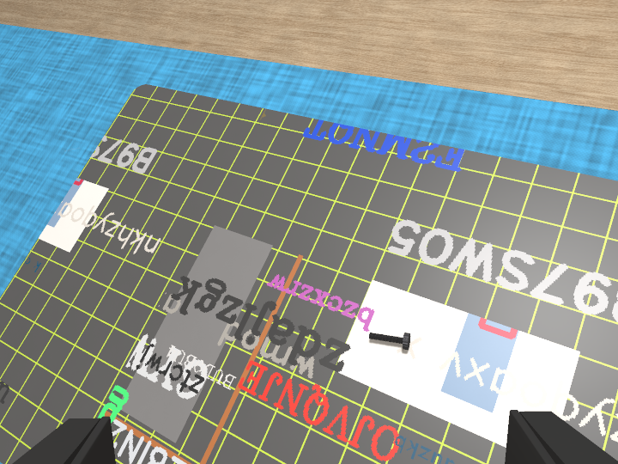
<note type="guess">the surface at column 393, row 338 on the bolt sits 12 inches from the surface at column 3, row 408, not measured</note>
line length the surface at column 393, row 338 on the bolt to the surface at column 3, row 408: 11 inches
